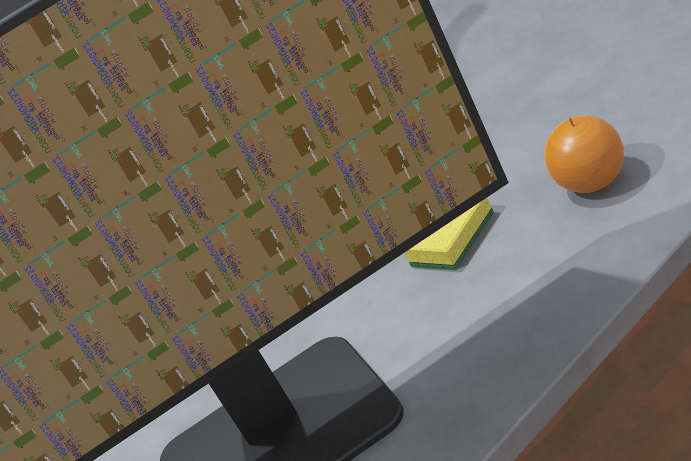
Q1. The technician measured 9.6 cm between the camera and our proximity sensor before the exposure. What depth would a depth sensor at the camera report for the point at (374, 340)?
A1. 134.1 cm or so.

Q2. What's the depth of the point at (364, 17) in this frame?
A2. The point at (364, 17) sits about 114 cm away.

